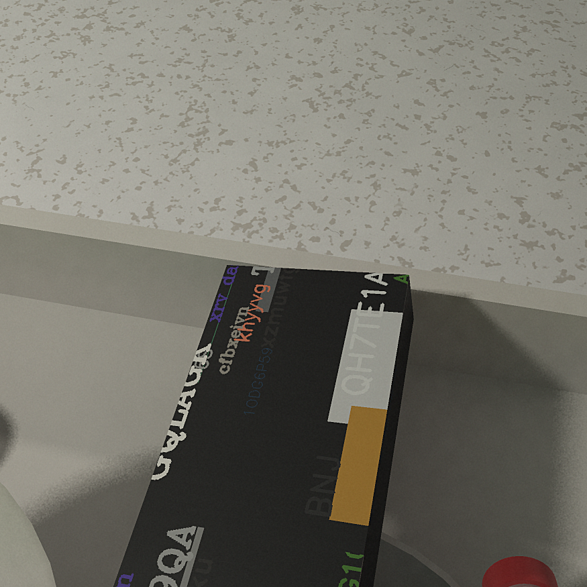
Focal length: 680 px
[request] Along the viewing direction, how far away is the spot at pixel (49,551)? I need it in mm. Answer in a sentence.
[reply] The distance between the lens and the spot at pixel (49,551) is 342 mm.
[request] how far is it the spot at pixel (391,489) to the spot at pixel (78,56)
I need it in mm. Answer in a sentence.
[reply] As the crow flies, the spot at pixel (391,489) to the spot at pixel (78,56) is 469 mm.
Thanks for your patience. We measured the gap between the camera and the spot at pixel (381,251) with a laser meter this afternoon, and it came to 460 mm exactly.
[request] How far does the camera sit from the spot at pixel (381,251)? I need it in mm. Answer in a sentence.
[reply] The depth of the spot at pixel (381,251) is 460 mm.
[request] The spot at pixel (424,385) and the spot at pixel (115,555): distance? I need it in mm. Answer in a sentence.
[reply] A straight line from the spot at pixel (424,385) to the spot at pixel (115,555) would be 191 mm long.
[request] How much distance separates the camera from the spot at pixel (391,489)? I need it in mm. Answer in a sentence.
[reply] The distance from the camera to the spot at pixel (391,489) is 356 mm.
